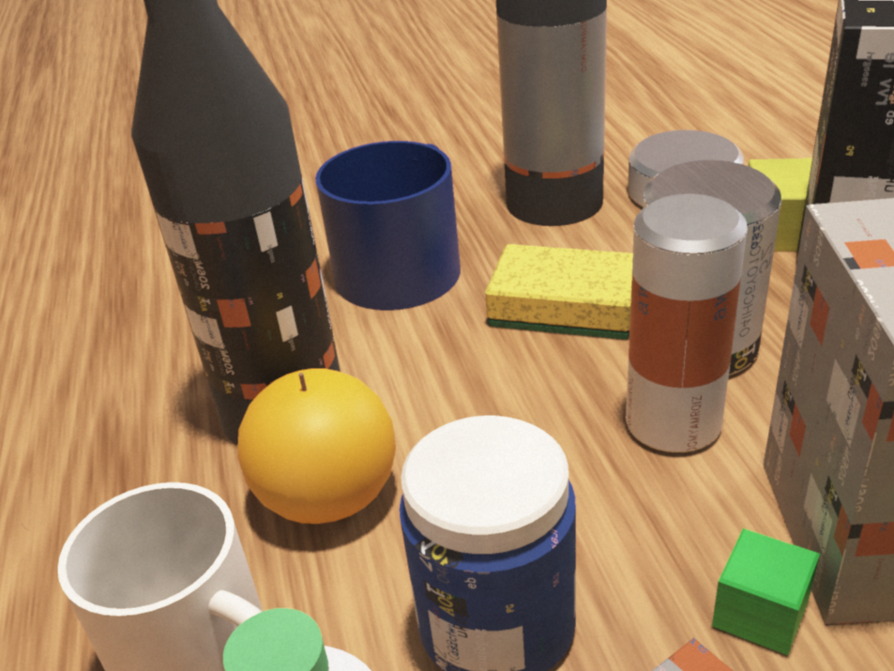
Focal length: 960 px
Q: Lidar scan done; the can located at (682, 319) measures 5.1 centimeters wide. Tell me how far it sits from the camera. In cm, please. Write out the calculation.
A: Physical size = 5.1 cm (your figure)
Opposite edges: (629, 321), (734, 325)
Size in the image = √((734 - 629)² + (325 - 321)²) = 105 px
Depth = focal length × physical size / size in the image = 960 × 5.1 / 105 = 46.6 cm
